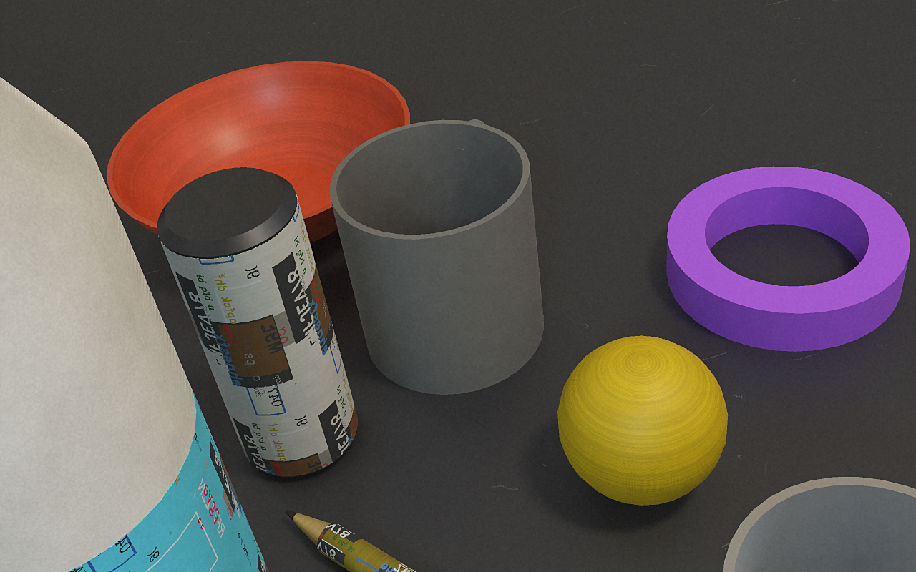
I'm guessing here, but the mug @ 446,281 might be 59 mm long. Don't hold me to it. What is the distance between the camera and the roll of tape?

The roll of tape is at a depth of 469 mm.

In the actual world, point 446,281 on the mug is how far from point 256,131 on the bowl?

Measured in 3D, the distance from point 446,281 on the mug to point 256,131 on the bowl is 258 mm.

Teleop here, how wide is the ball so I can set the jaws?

Width-wise, the ball comes in at 64 mm.

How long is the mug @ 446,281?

Along its longest axis, the mug @ 446,281 measures 127 mm.

